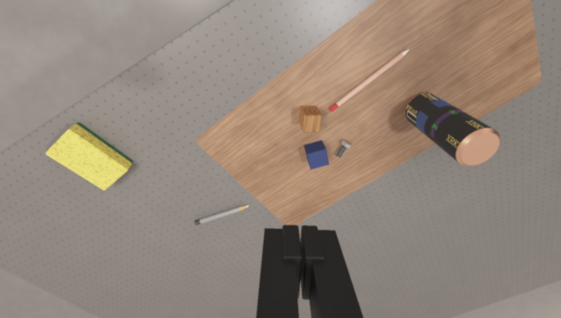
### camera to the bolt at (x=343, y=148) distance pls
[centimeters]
Around 44.5 cm

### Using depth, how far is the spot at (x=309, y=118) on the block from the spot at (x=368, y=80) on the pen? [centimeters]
Around 10.6 cm

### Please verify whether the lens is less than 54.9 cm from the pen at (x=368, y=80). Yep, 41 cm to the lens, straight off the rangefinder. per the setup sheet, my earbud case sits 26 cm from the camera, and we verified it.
Yes

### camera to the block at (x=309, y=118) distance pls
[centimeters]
Around 39.7 cm

